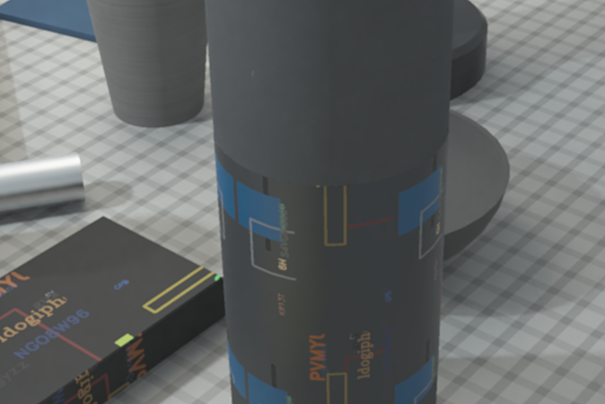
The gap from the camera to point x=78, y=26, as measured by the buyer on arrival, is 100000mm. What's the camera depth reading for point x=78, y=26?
Roughly 913mm. The 100000mm figure must have the wrong number or unit.
